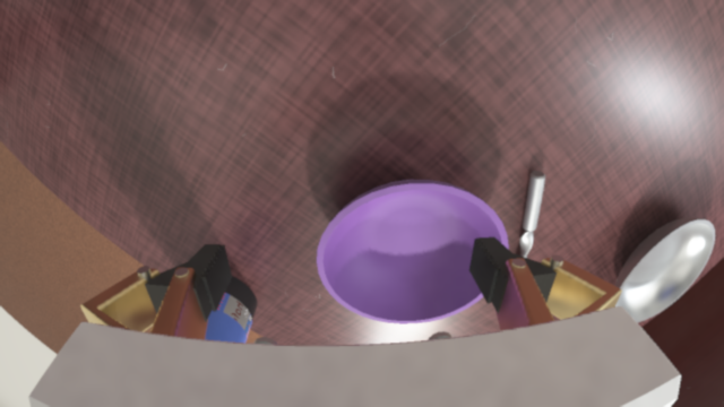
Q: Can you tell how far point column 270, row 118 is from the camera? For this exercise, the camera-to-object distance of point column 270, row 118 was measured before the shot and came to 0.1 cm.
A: I think there's been a mix-up: it looks like 14.1 cm, not 0.1 cm.
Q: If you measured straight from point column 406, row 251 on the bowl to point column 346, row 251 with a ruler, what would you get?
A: Roughly 3.3 cm.
